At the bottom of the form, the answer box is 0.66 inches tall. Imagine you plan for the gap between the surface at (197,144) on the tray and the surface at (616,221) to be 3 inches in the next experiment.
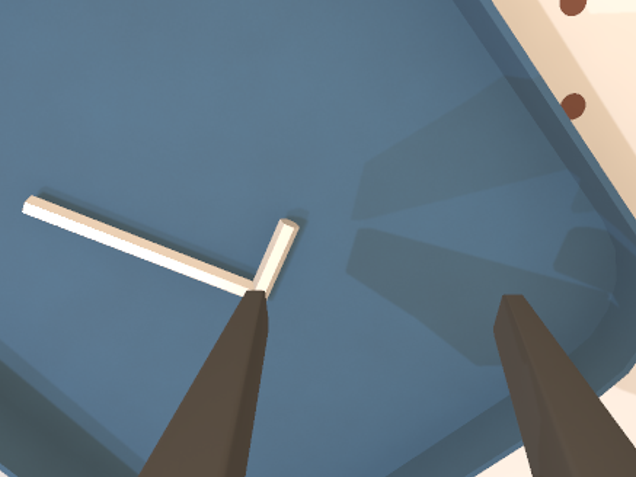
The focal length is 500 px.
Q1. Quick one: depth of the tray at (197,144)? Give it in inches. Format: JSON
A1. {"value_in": 6.2}

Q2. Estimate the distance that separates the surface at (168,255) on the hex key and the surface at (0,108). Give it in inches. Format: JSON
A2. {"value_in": 2.6}

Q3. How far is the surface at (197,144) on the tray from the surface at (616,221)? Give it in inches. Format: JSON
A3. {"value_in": 5.2}

